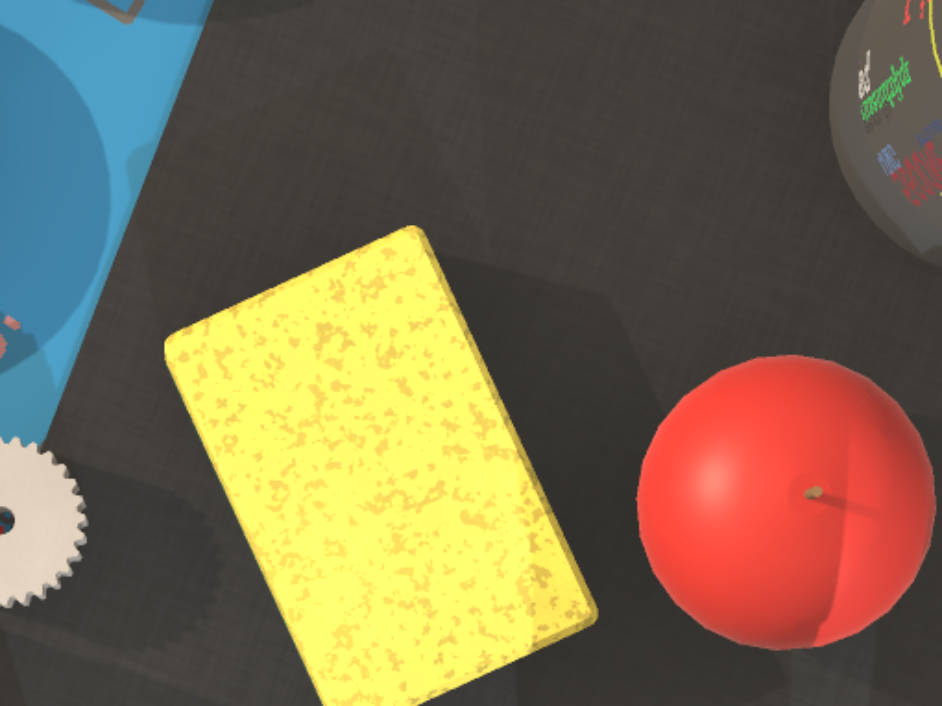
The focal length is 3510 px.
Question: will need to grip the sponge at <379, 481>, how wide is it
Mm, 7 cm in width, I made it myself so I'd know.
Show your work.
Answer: Physical size ~ 7.0 cm (given)
No estimate is needed, so the answer is 7.0 cm.
